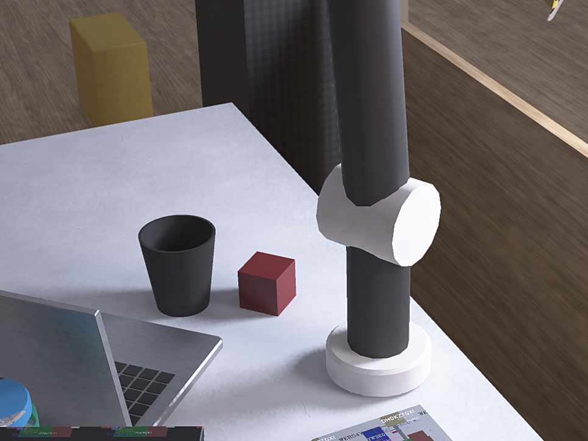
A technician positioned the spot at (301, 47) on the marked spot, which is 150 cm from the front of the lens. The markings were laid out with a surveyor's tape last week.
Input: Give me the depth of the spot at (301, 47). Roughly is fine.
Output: 150 cm
